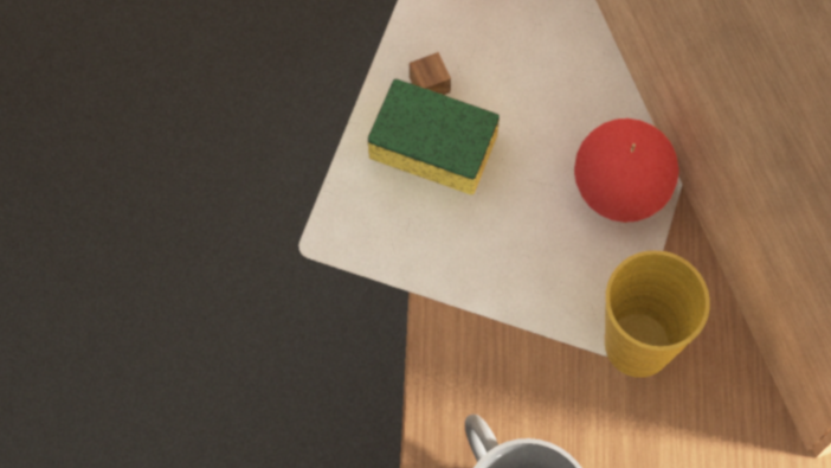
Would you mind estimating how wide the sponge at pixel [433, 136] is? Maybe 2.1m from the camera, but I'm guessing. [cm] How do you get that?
Distance from the camera ≈ 120.2 cm
Edges: (377, 116), (489, 156)
Span in the image = √((489 − 377)² + (156 − 116)²) = 119 px
Focal length ≈ 1520 px
True span = distance from the camera × span in the image ÷ focal length = 120.2 × 119 ÷ 1520 = 9.4 cm
